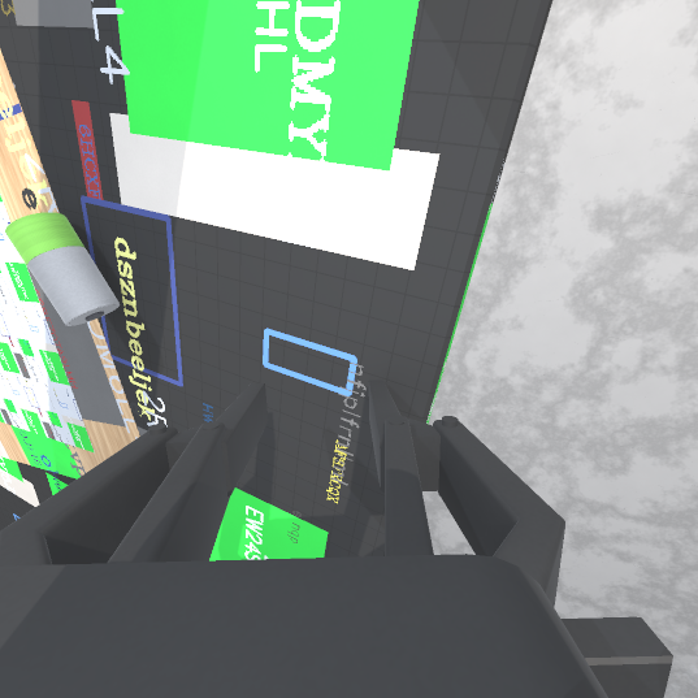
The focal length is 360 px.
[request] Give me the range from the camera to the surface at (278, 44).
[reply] 11.8 cm
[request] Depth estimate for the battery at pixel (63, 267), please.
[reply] 17 cm
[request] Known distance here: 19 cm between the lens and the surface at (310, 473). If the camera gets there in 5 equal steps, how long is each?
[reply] 3.8 cm
